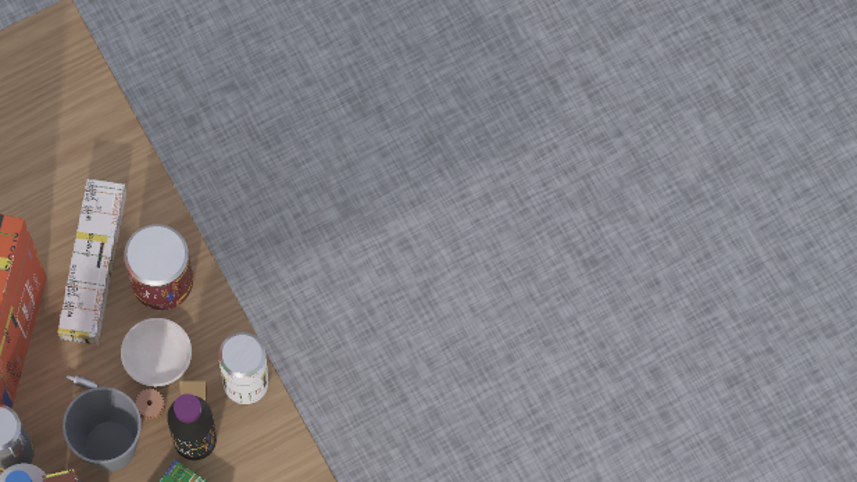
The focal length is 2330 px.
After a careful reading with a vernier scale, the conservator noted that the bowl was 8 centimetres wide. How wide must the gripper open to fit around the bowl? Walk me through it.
Real size = 8.0 cm (from the question)
No estimate is needed, so the answer is 8.0 cm.
